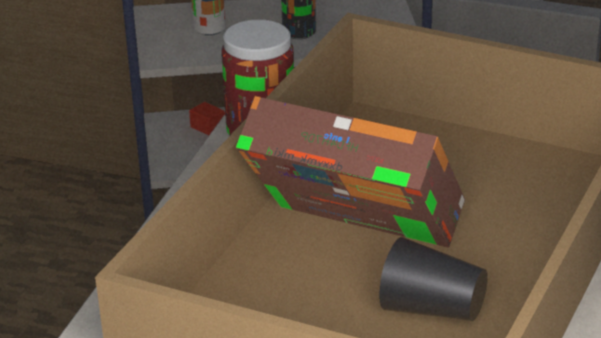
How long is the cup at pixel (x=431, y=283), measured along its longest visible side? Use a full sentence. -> The longest visible dimension of the cup at pixel (x=431, y=283) is 0.11 metres.
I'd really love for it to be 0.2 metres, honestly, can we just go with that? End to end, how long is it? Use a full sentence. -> The longest visible dimension of the cup at pixel (x=431, y=283) is 0.11 metres.
